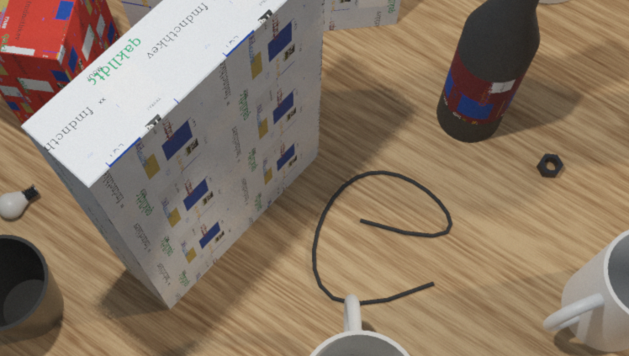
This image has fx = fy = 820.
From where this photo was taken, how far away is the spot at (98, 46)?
26.9in

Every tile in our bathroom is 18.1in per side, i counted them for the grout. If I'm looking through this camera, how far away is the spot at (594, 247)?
28.3in

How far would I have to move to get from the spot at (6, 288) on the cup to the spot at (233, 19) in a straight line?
14in

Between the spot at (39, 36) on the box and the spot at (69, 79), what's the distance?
1.5in

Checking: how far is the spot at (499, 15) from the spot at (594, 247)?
9.6in

